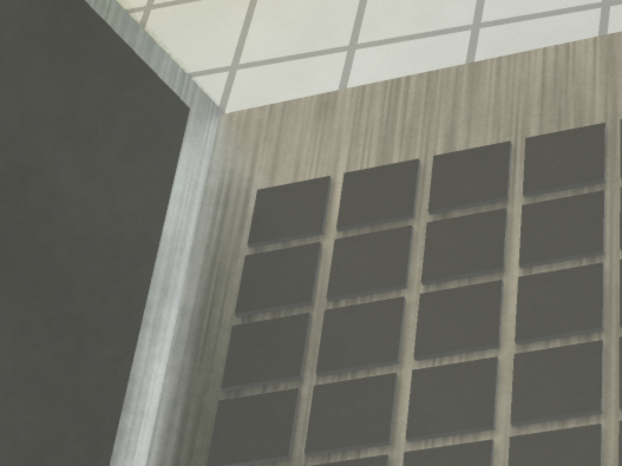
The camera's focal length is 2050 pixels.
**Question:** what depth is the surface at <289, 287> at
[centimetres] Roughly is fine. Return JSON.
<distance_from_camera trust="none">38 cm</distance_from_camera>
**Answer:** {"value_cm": 40}

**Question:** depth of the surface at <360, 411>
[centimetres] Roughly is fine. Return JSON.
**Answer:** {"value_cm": 37}

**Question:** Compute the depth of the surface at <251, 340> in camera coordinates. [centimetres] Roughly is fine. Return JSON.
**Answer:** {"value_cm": 39}

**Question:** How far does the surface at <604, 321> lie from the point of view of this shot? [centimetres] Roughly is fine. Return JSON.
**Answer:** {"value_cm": 36}

